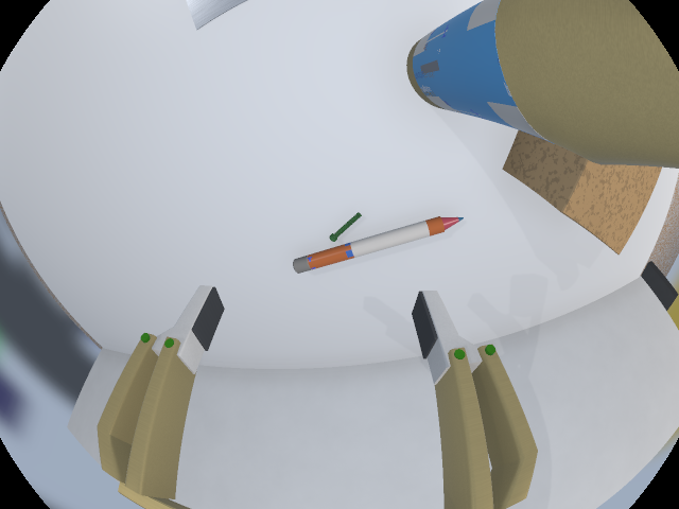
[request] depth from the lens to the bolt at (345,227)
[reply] 176 mm
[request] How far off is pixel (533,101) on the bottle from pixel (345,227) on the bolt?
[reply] 149 mm
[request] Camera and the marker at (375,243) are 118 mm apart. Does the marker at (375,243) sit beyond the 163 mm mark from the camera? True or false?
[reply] false
